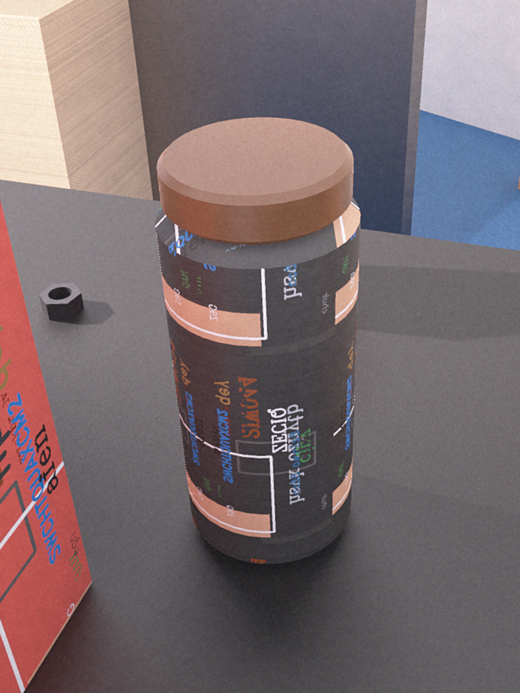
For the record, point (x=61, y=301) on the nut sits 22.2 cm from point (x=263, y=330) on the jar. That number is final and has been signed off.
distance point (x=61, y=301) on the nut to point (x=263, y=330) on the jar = 22.2 cm
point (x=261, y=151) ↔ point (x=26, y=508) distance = 12.7 cm
